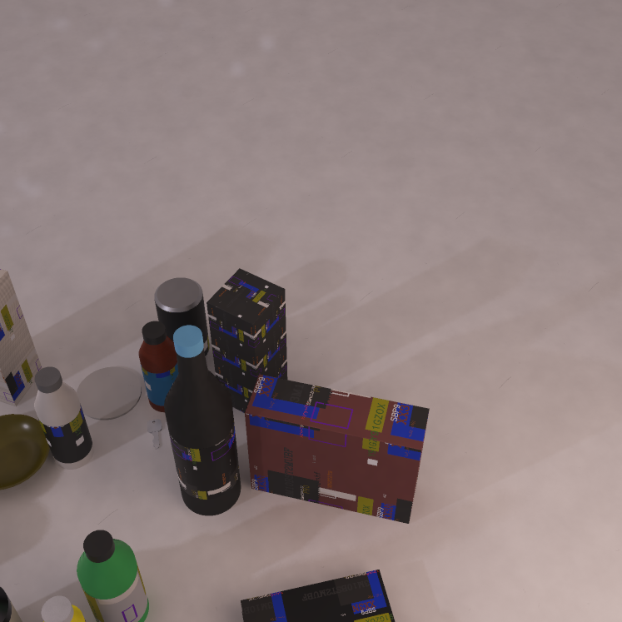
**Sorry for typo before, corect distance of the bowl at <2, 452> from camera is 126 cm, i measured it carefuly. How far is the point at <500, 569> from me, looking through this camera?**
114 cm

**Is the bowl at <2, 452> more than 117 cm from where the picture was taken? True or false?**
true

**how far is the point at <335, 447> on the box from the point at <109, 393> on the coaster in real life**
42 cm

